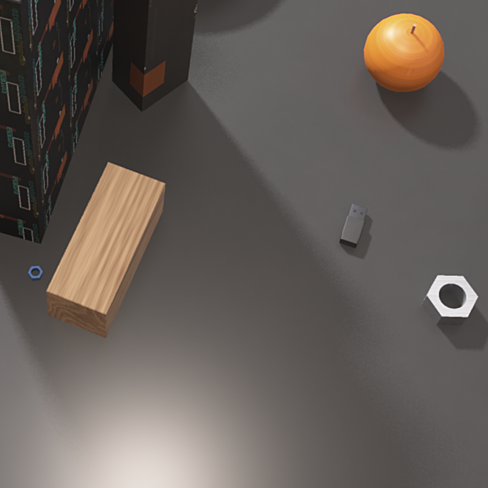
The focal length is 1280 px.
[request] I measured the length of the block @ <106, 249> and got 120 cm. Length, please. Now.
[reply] Roughly 120 mm. The 120 cm figure must have the wrong number or unit.
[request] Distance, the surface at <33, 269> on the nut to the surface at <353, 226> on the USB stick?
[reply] around 244 mm
